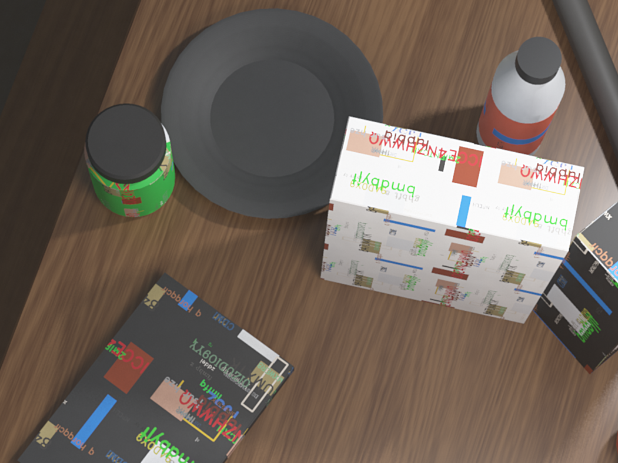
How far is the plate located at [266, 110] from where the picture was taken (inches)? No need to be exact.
~55 inches
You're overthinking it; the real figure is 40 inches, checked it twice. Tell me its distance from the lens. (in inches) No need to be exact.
40 inches
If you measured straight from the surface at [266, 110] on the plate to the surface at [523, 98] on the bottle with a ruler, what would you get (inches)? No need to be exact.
~6 inches
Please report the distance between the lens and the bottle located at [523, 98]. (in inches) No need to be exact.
~36 inches
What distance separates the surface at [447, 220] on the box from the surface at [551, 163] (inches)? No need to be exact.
~2 inches
